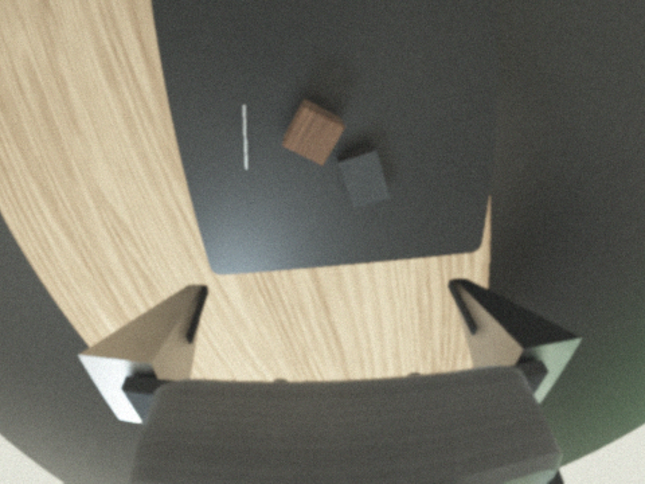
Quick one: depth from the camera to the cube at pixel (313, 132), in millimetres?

~340 mm

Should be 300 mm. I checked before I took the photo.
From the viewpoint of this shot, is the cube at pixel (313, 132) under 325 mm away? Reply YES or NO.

YES

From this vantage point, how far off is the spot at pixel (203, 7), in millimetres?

~269 mm

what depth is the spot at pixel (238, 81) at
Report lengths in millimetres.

~310 mm

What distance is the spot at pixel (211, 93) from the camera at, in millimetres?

~314 mm

